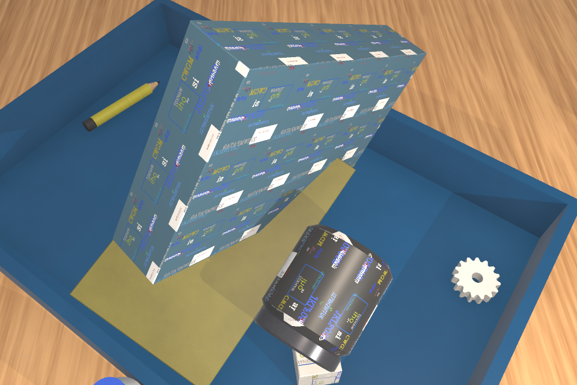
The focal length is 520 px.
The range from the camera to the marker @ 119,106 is 69.5 cm.
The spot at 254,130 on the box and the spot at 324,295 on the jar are 14.8 cm apart.
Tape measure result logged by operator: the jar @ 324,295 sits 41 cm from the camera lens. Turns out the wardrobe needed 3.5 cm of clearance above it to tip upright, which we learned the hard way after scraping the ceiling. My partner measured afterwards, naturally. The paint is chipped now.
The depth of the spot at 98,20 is 81.4 cm.
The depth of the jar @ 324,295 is 41 cm.
